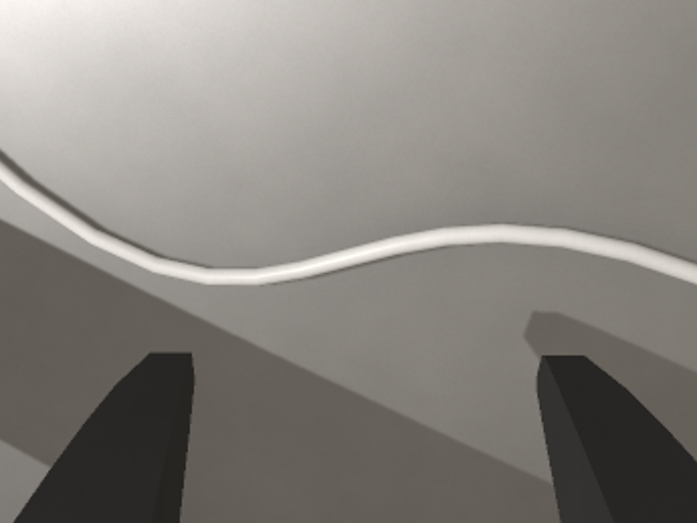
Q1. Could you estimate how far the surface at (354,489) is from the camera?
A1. 297 mm

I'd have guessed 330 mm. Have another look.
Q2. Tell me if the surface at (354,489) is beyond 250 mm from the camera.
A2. Yes

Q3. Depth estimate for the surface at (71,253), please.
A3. 274 mm

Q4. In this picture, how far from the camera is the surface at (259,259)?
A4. 263 mm

